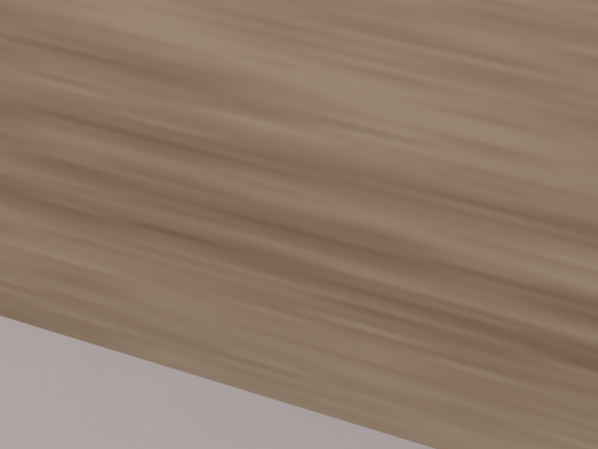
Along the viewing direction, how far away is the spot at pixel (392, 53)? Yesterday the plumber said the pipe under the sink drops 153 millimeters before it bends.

It's 556 millimeters away.

